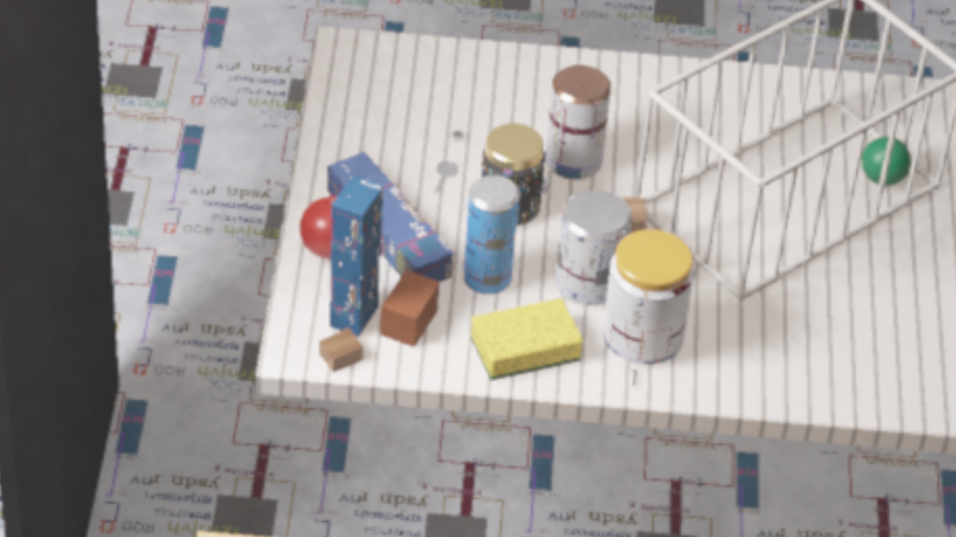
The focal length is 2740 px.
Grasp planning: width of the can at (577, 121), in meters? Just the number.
0.06
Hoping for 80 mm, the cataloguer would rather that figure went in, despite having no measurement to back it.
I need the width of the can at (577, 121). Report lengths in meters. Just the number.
0.06
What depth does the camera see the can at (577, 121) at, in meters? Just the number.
3.01
